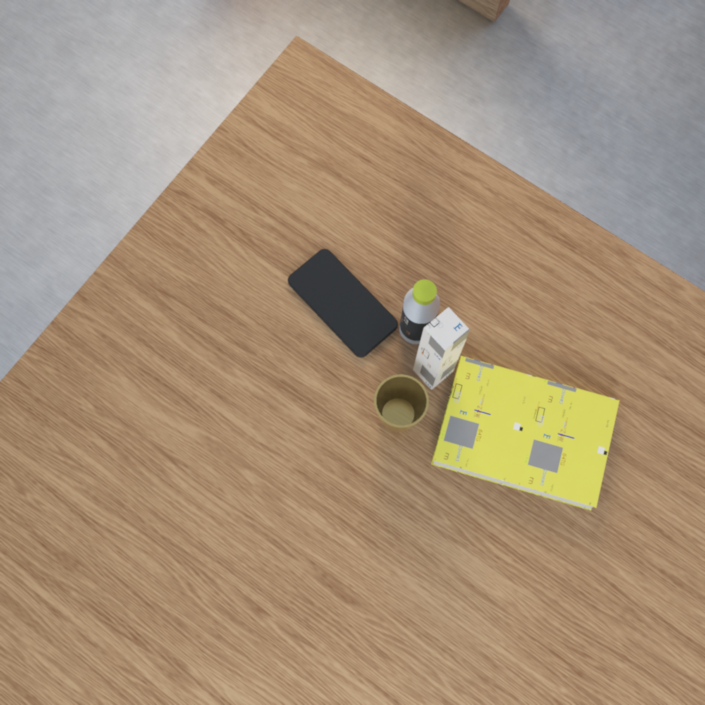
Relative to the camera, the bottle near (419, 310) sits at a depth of 1242 mm.
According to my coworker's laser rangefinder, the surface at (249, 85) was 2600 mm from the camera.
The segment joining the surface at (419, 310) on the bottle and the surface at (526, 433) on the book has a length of 238 mm.
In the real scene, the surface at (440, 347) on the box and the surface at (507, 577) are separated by 347 mm, point to point.
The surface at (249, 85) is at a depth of 2600 mm.
